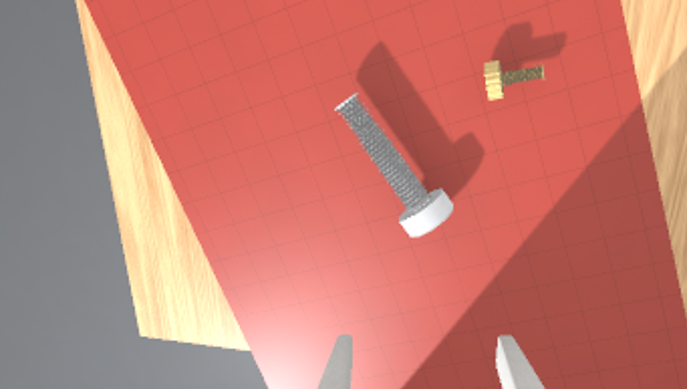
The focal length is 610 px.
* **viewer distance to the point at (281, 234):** 39.2 cm.
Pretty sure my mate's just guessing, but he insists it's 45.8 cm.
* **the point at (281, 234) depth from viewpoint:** 39.2 cm.
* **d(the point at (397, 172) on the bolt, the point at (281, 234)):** 9.9 cm.
